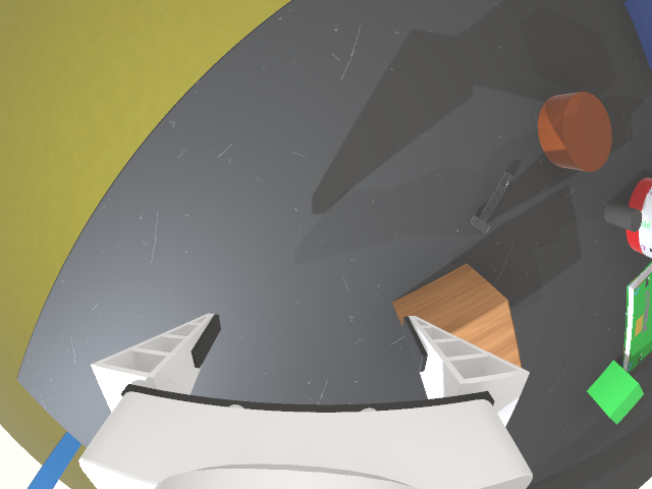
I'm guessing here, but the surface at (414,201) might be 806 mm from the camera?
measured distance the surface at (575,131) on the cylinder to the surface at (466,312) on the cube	119 mm
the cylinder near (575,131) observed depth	126 mm
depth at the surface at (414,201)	163 mm
